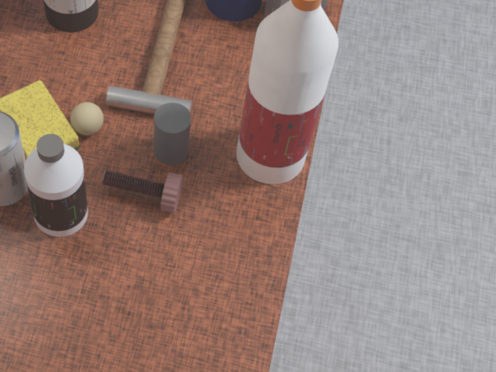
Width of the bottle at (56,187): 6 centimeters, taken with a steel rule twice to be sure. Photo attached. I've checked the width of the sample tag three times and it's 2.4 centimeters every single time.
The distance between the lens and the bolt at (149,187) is 102 centimeters.
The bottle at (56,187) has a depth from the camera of 93 centimeters.
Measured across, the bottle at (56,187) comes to 6 centimeters.
